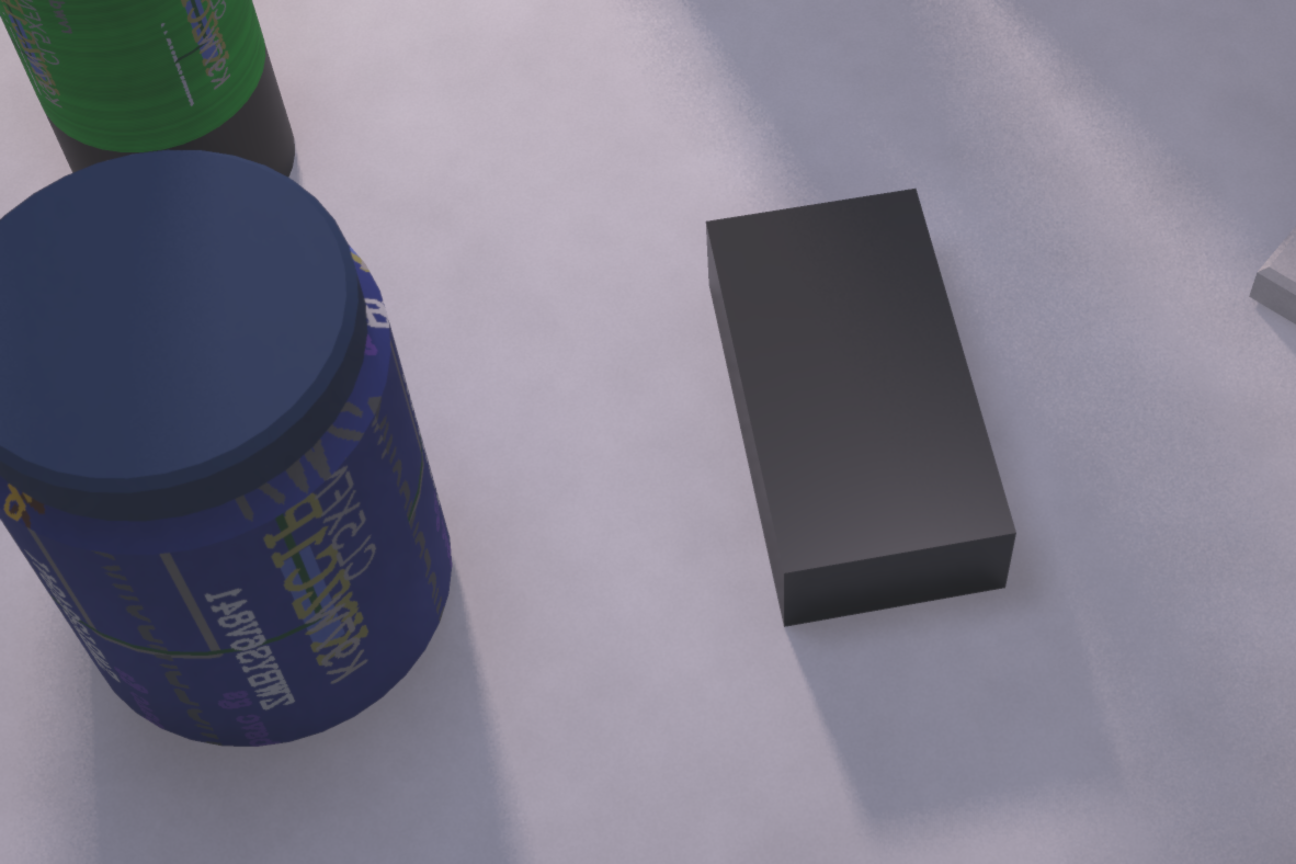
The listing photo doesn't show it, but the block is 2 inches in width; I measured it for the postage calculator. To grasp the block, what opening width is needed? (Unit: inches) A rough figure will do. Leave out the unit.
2
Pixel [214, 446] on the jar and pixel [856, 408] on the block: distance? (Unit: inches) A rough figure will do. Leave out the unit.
6
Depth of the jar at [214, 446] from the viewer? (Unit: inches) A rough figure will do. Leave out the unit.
14
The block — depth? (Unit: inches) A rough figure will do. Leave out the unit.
18
